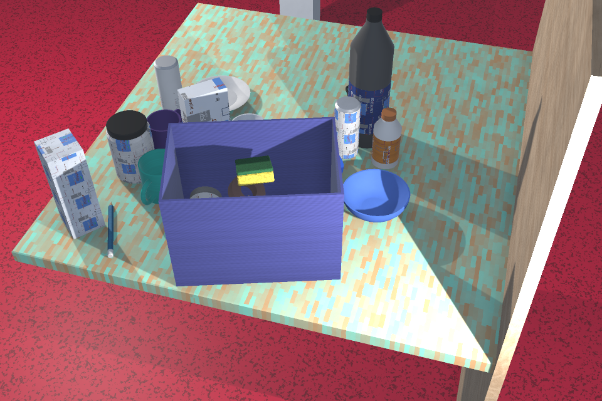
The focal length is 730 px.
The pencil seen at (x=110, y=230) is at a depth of 1.42 m.
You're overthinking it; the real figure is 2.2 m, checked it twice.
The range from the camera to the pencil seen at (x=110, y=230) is 2.2 m.
